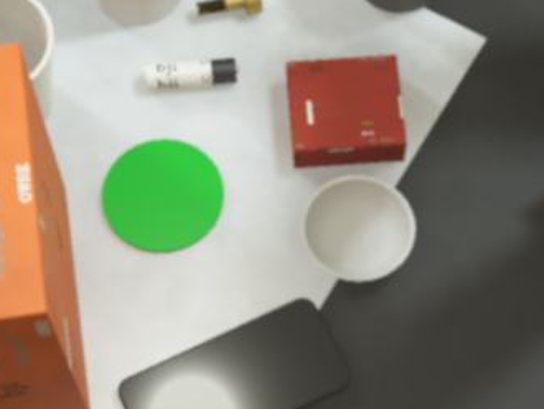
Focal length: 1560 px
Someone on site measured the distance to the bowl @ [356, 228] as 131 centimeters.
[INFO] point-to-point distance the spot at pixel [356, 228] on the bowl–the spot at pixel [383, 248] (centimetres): 3
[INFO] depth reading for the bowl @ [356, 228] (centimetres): 131
